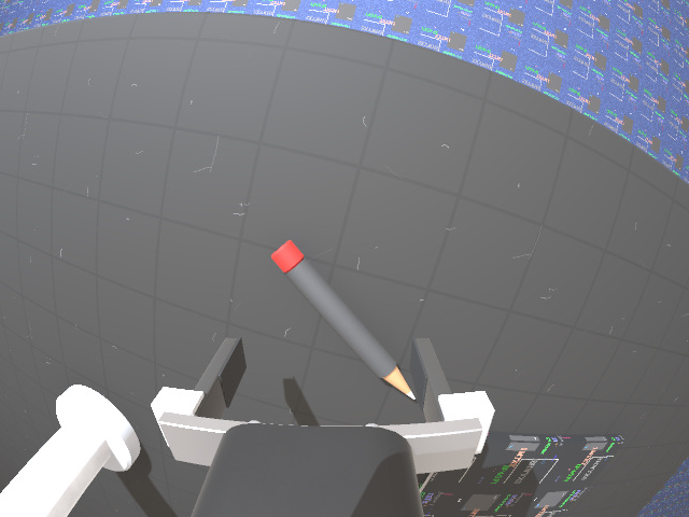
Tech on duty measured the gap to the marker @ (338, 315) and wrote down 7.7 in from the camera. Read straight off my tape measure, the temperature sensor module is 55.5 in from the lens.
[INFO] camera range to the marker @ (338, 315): 7.7 in
